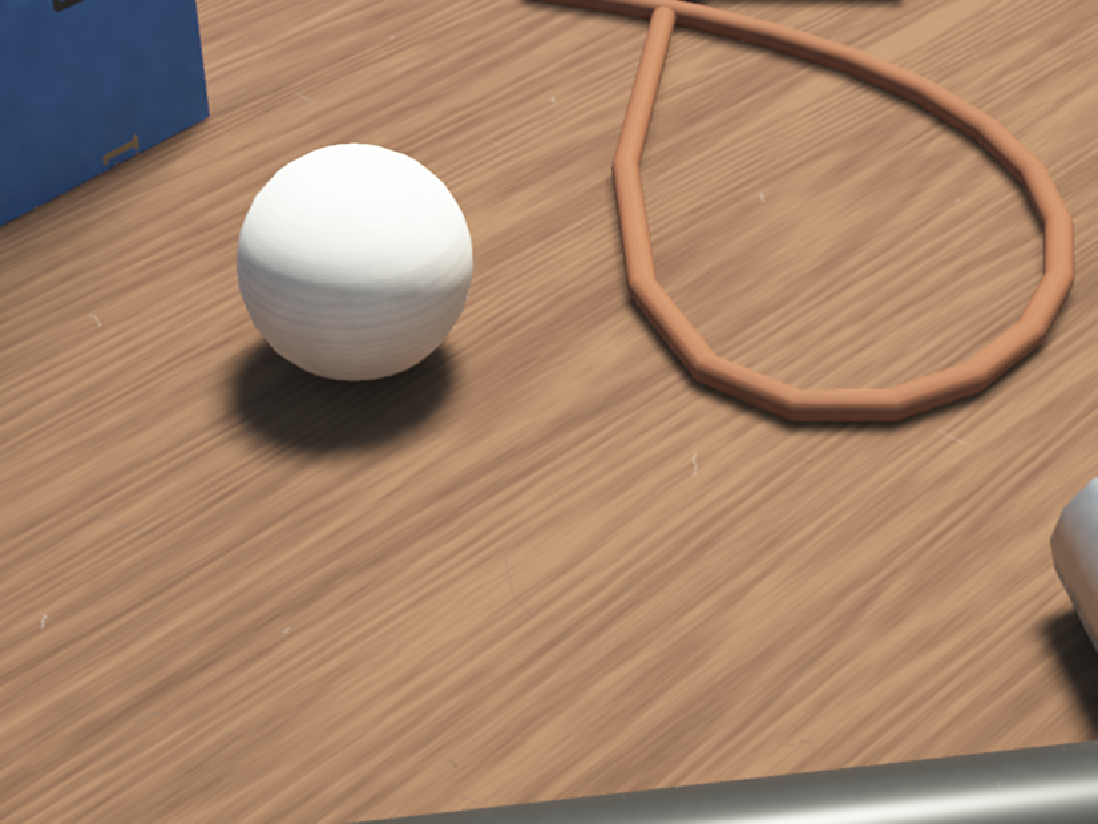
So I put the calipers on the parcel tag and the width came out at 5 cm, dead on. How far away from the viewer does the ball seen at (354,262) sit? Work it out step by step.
Physical size ≈ 3.9 cm
Endpoints: (237, 263), (471, 263)
Size in the image = 471 − 237 = 234 px
Focal length ≈ 2080 px
Depth = focal length × physical size / size in the image = 2080 × 3.9 / 234 = 34.7 cm
